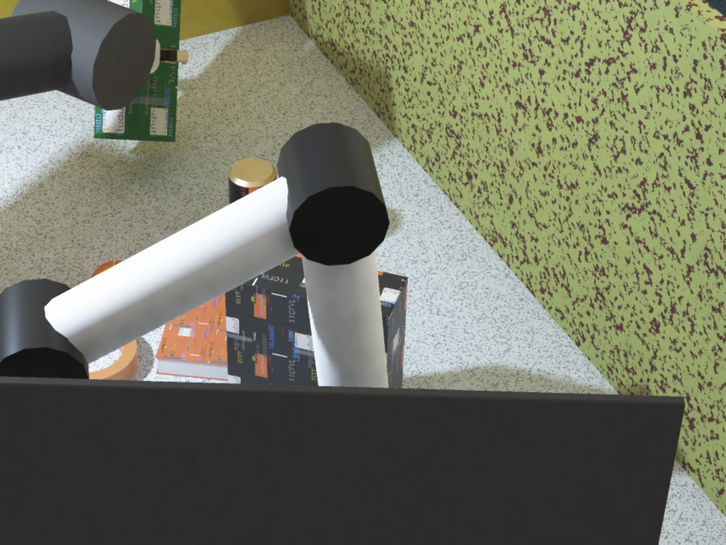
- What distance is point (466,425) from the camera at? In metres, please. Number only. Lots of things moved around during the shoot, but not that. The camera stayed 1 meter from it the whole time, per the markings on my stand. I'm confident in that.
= 1
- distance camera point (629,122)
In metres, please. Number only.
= 1.432
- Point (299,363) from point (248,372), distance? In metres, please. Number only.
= 0.05
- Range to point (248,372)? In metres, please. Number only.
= 1.466
